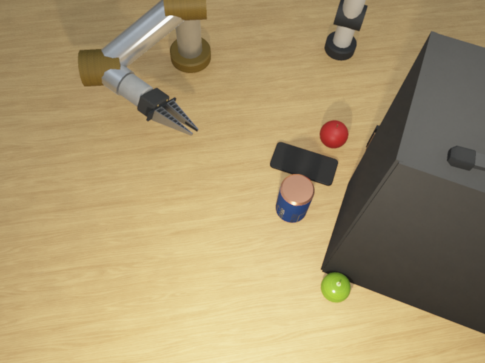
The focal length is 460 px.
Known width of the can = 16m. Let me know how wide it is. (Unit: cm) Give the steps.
16m can't be right, so I'll go by the picture.
Distance ≈ 97.2 cm
Opposite edges: (278, 194), (310, 202)
Apparent size = √((310 − 278)² + (202 − 194)²) = 33 px
Real size = distance × apparent size / focal length = 97.2 × 33 / 460 = 7.0 cm
